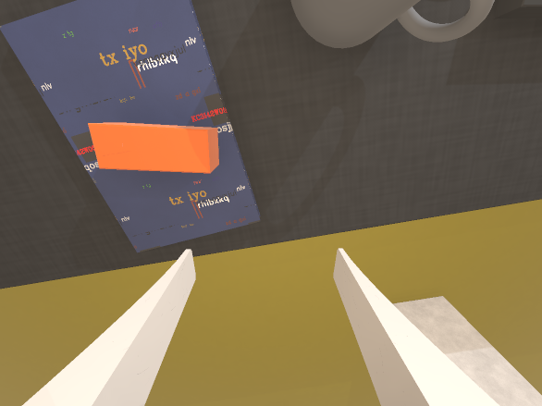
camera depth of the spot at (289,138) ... 20.3 cm
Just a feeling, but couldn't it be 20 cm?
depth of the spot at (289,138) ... 20.3 cm
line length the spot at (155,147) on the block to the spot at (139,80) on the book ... 6.4 cm
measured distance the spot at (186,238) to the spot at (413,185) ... 25.1 cm
